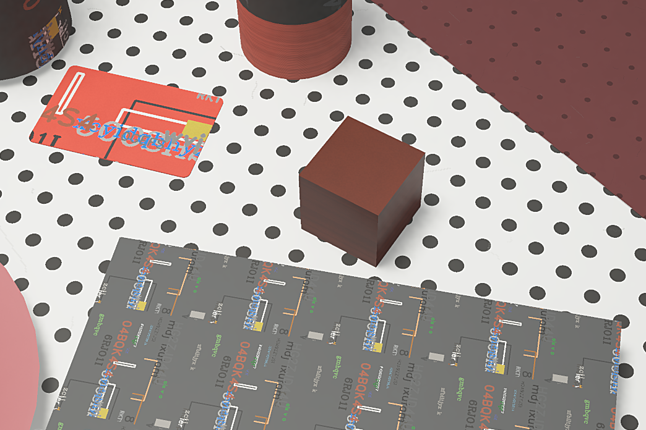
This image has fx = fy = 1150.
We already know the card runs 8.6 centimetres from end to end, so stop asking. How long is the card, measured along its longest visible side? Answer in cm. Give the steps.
True size = 8.6 cm (your figure)
So the length is 8.6 cm.
